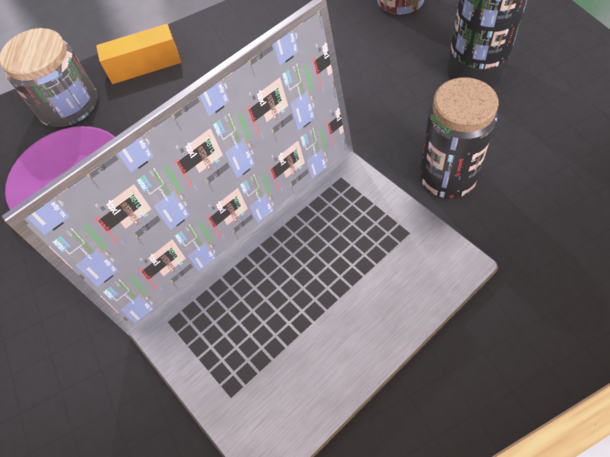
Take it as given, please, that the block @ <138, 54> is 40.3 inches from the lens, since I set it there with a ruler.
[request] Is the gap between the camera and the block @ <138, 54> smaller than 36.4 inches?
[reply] No
